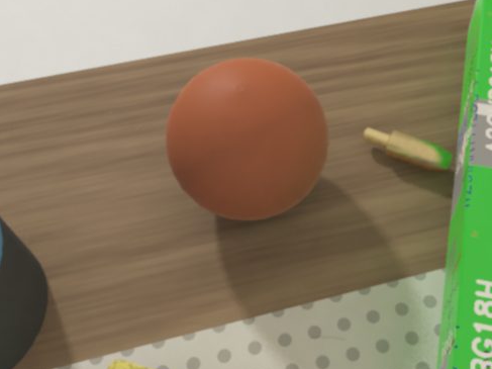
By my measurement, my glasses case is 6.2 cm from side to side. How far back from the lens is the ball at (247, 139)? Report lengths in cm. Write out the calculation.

True size ≈ 5.4 cm
Endpoints: (166, 139), (328, 139)
Apparent size = 328 − 166 = 162 px
Focal length ≈ 640 px
Depth = focal length × true size / apparent size = 640 × 5.4 / 162 = 21.3 cm
